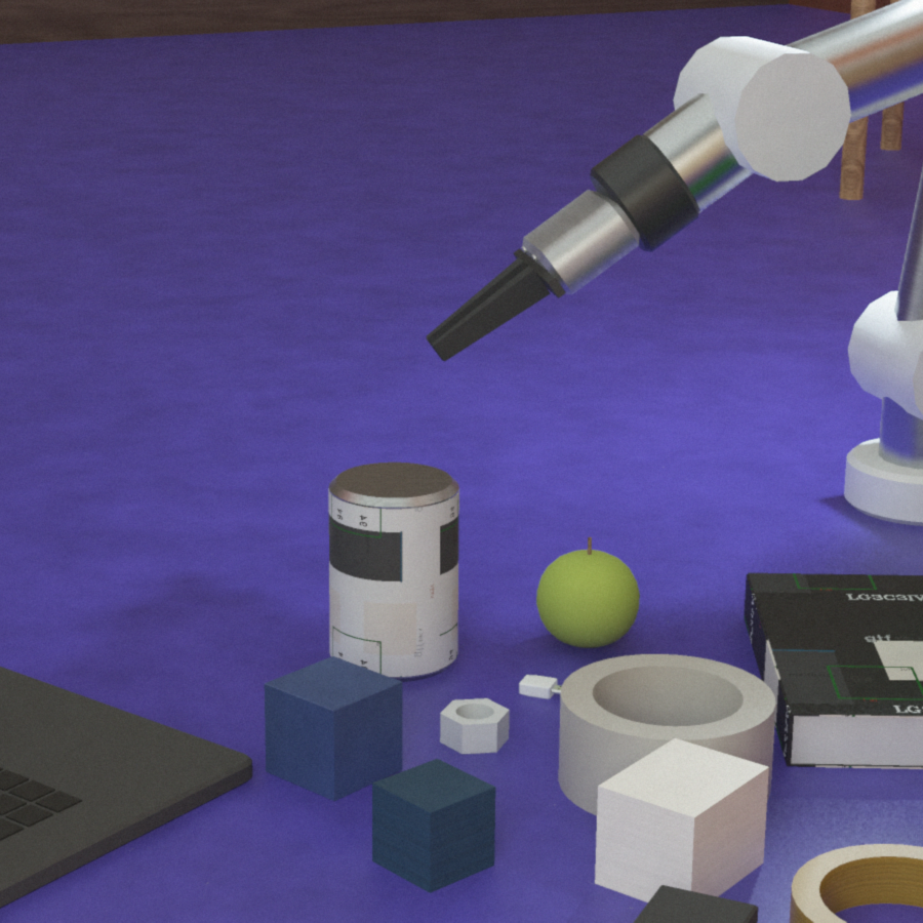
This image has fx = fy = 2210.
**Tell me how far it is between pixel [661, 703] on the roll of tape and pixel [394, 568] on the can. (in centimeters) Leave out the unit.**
17

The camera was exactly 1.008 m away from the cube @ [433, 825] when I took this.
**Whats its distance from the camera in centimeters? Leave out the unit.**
100.8

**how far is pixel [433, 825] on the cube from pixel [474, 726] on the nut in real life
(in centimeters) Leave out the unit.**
15.2

